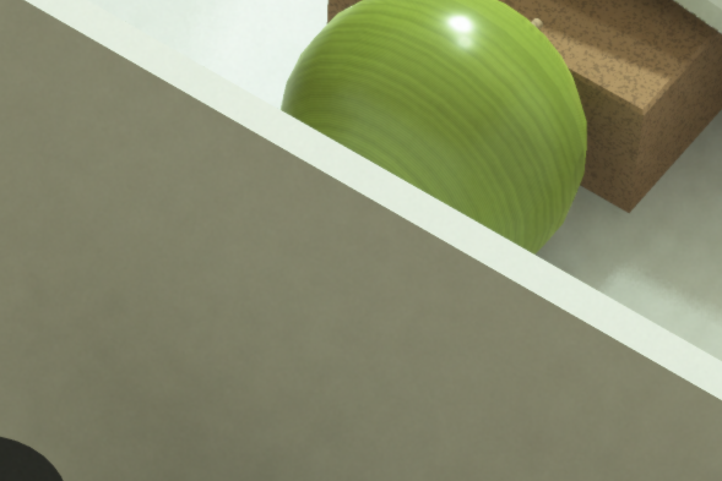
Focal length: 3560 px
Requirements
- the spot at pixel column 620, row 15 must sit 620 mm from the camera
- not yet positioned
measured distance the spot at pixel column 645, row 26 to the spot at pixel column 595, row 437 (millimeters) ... 210
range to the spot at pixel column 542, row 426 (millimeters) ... 576
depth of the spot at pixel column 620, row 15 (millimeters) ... 764
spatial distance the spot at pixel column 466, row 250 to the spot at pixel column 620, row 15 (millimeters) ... 217
